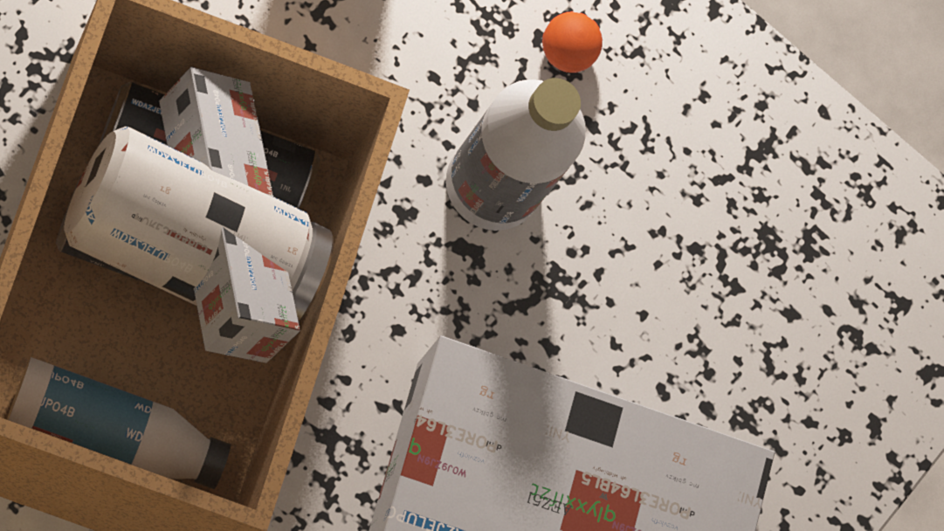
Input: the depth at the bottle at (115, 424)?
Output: About 7.7 ft
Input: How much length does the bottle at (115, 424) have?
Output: About 0.4 ft
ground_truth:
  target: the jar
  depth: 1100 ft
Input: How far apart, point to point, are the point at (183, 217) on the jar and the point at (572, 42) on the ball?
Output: About 1.1 ft
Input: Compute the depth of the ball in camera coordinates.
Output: About 8.2 ft
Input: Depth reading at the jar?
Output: 1100 ft can't be right. It looks like about 7.5 ft.
